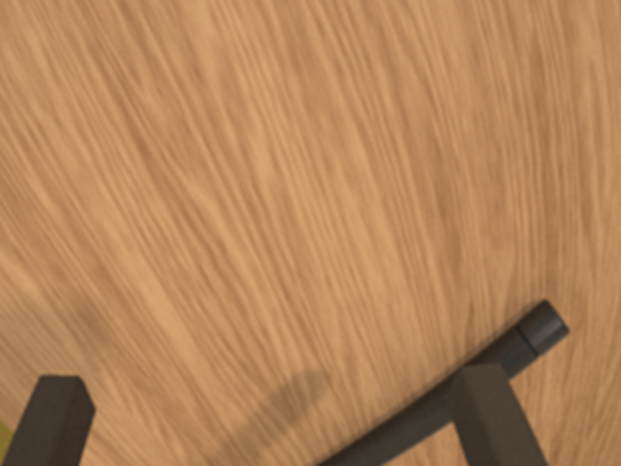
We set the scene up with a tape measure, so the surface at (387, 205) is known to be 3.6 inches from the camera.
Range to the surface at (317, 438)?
4.9 inches
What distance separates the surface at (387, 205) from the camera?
3.6 inches
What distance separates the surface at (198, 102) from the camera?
3.1 inches
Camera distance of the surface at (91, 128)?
3.1 inches
